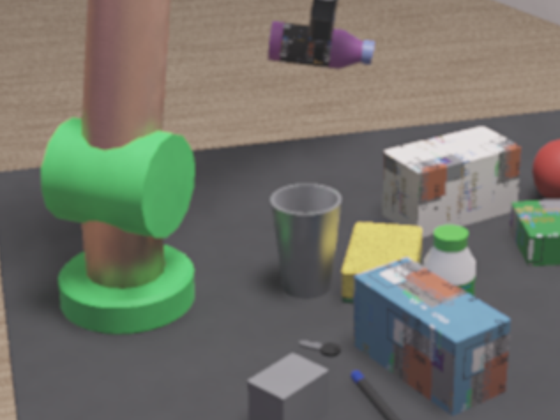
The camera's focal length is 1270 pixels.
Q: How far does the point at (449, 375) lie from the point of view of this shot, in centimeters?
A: 102.9
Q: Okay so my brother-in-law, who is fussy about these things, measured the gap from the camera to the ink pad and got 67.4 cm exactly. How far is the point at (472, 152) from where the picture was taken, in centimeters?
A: 133.7
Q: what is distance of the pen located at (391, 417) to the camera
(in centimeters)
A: 102.9
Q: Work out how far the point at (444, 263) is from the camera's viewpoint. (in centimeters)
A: 111.6
